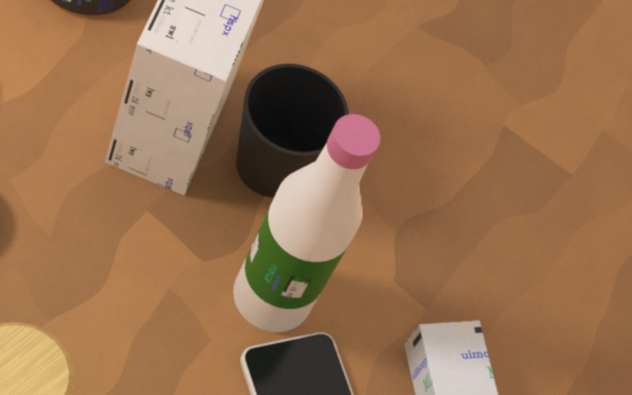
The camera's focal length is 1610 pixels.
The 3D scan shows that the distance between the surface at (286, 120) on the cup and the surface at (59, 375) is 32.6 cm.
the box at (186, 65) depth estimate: 108.5 cm
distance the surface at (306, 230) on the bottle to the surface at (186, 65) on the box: 14 cm
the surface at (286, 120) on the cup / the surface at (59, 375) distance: 32.6 cm
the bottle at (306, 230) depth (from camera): 106 cm
